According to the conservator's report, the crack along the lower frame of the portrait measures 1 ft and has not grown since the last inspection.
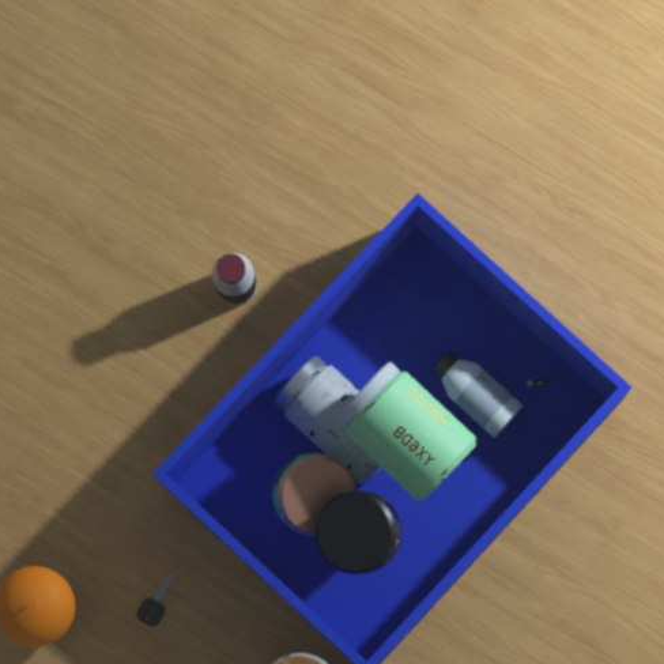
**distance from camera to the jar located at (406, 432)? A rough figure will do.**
The jar located at (406, 432) sits about 9 ft away.

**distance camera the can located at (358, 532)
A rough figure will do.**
About 9 ft from the camera.

